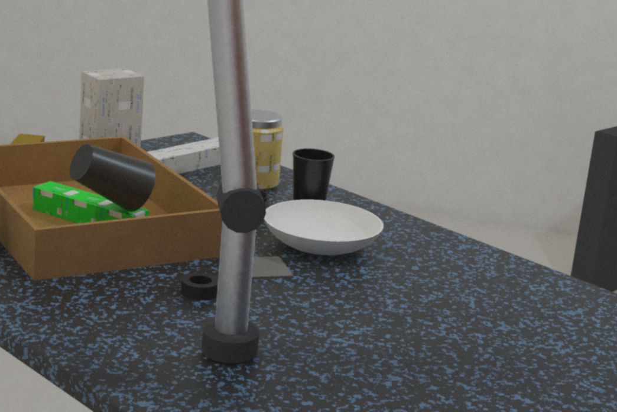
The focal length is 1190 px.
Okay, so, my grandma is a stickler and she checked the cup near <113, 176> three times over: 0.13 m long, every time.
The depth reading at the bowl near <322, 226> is 1.97 m.
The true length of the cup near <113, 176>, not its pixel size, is 0.13 m.
